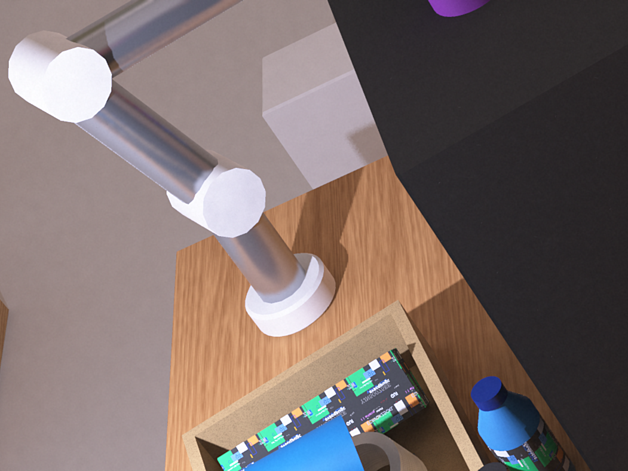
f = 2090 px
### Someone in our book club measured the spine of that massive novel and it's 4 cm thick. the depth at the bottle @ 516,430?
It's about 185 cm away.

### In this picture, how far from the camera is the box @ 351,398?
The camera is 202 cm from the box @ 351,398.

